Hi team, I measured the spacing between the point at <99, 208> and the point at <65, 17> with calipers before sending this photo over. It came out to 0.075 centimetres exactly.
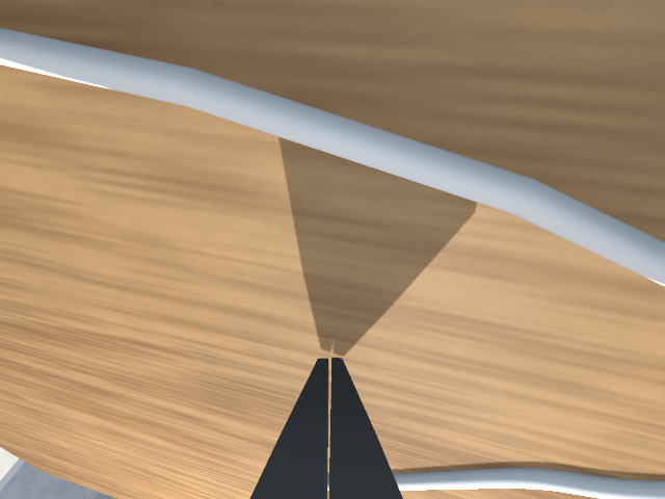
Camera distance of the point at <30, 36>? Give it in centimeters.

6.5 centimetres

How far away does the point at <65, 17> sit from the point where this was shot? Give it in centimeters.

6.5 centimetres

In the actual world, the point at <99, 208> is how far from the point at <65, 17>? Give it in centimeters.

0.075 centimetres can't be right. It looks like about 4.9 centimetres.

